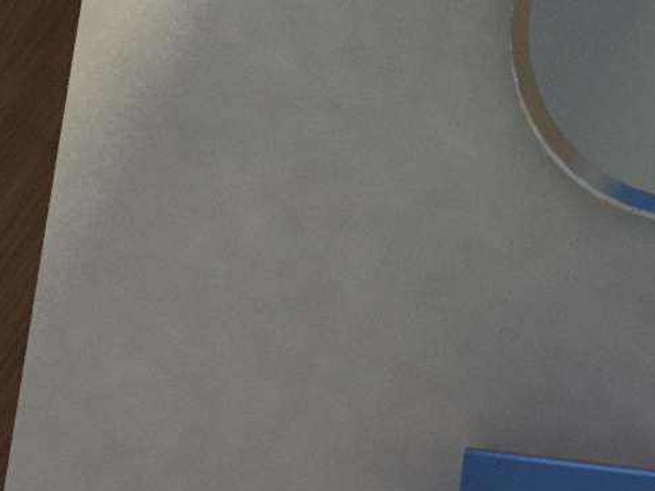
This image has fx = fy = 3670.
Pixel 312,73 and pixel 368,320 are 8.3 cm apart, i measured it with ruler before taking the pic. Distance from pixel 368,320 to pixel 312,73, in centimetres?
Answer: 8.3 cm
